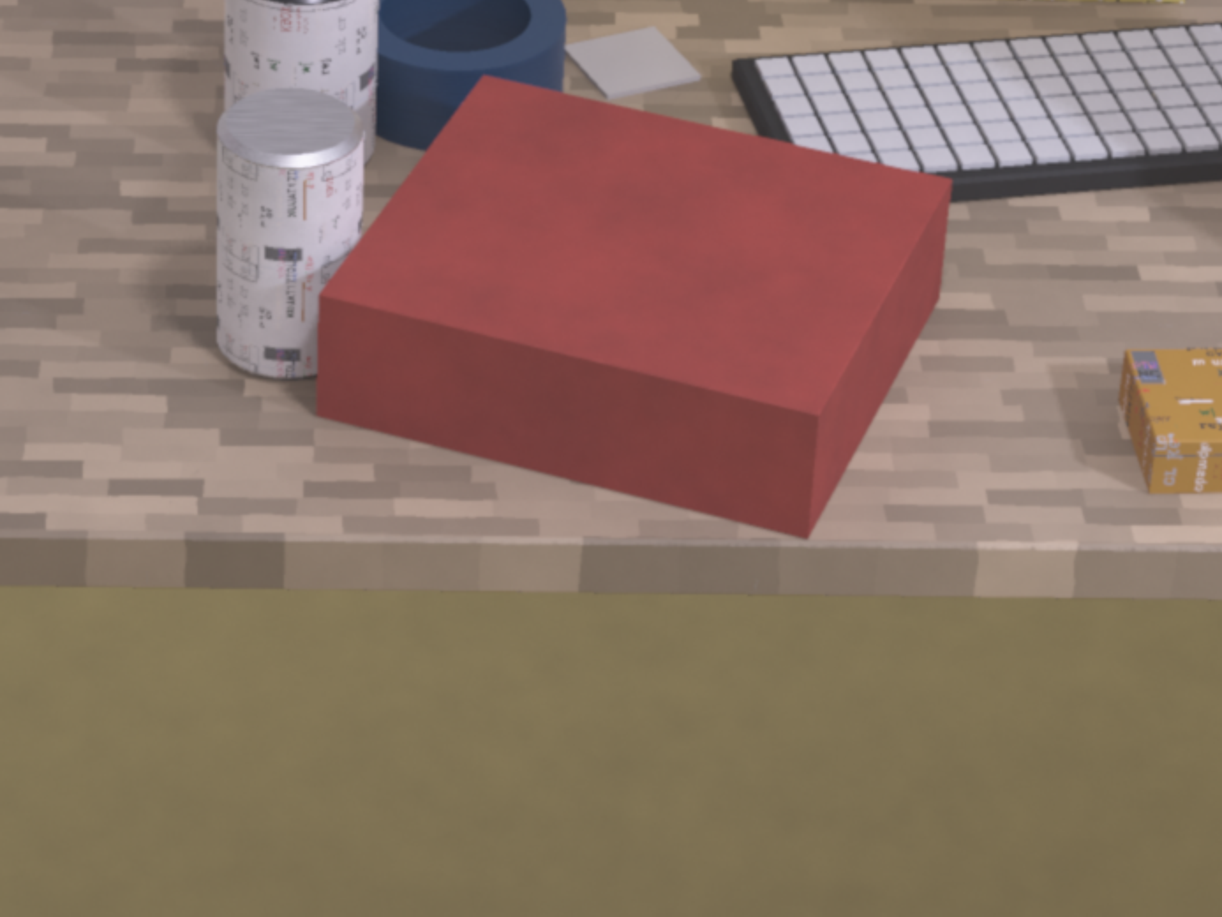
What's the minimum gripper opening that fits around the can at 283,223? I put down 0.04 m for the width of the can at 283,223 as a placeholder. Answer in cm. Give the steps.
Distance ≈ 208.1 cm
Endpoints: (217, 234), (360, 234)
Size in the image = 360 - 217 = 143 px
Focal length ≈ 4610 px
Actual size = distance * size in the image / focal length = 208.1 * 143 / 4610 = 6.5 cm
